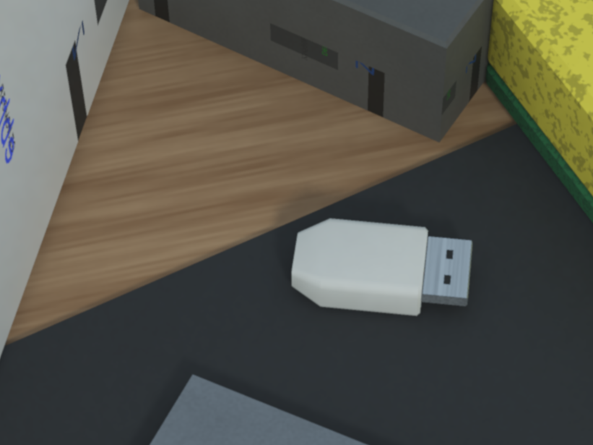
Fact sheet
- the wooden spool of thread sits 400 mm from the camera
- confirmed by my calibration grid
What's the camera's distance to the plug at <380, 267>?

351 mm

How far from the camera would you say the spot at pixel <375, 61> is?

374 mm

